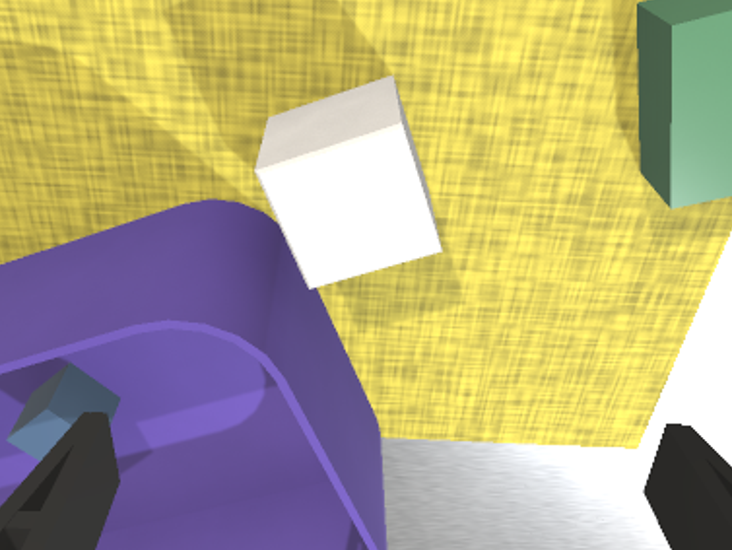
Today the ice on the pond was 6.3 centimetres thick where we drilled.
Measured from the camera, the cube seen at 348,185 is 20.7 centimetres away.
